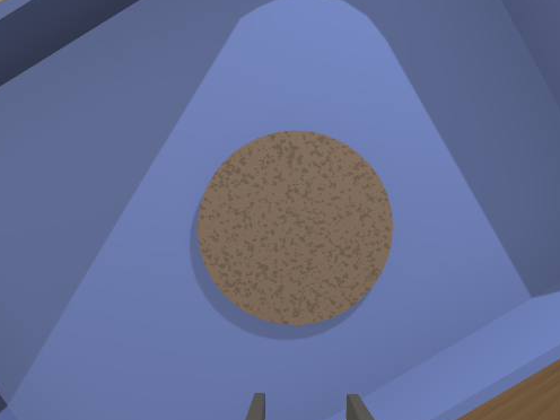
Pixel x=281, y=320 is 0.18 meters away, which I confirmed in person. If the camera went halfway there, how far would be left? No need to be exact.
That comes to 0.09 meters.
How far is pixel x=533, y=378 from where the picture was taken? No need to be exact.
It's 0.19 meters away.
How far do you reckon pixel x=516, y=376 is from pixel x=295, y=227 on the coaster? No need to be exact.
It comes to 0.1 meters.
